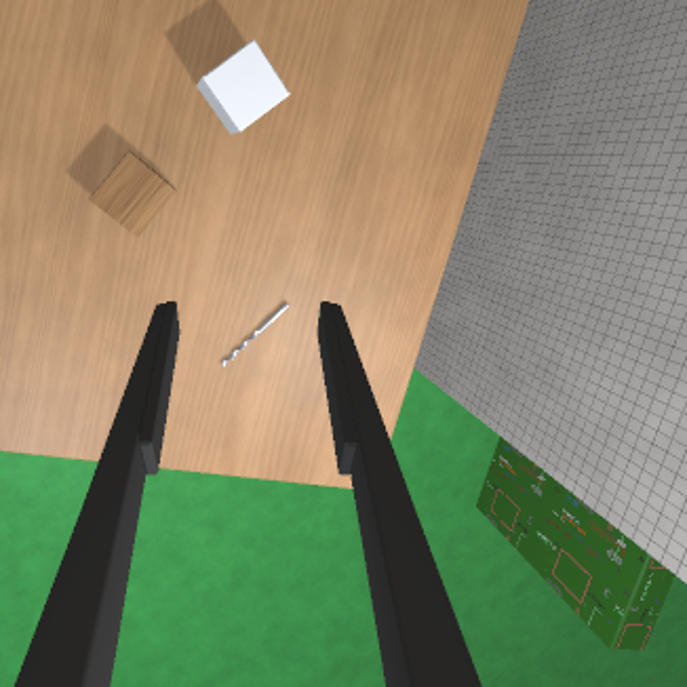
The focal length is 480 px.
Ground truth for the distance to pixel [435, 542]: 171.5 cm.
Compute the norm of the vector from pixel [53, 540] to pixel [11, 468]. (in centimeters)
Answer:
About 22.9 cm.
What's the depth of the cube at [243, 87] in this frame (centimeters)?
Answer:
About 25.4 cm.
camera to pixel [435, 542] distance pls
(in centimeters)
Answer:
171.5 cm.
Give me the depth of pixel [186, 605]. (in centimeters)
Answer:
About 145.4 cm.
